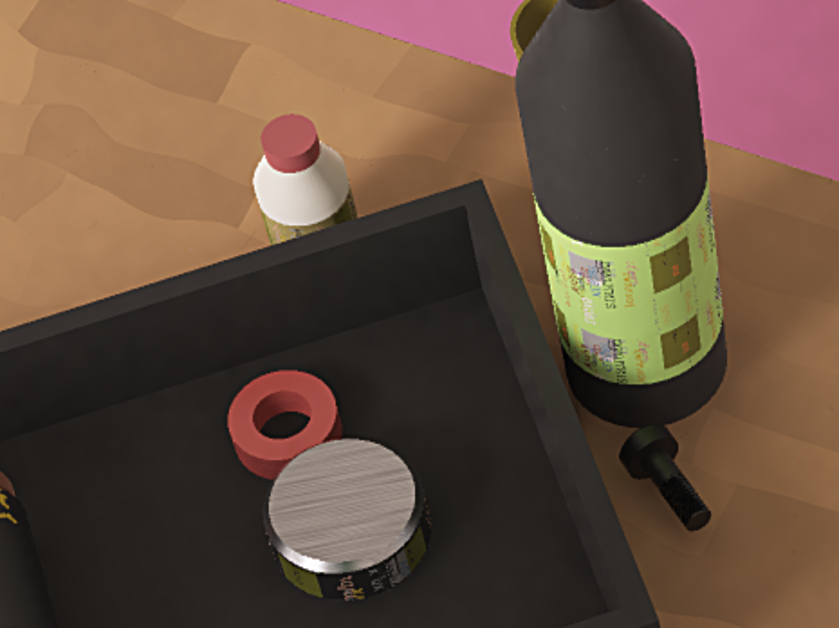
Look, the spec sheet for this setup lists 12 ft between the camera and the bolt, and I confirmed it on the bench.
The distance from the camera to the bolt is 12 ft.
